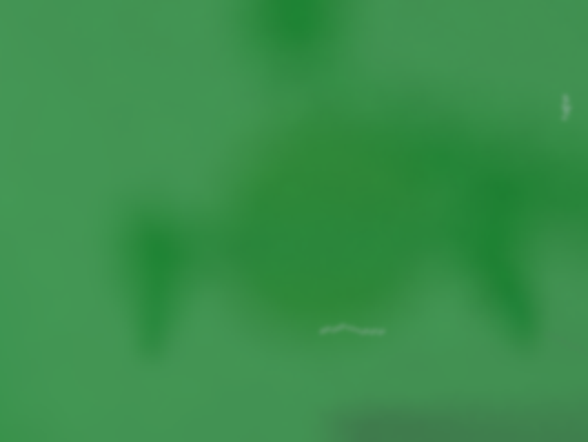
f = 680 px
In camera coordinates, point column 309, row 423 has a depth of 0.14 m.
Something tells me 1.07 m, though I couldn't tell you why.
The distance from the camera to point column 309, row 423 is 0.14 m.
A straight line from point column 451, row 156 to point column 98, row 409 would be 0.09 m long.
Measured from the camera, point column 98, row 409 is 0.14 m away.
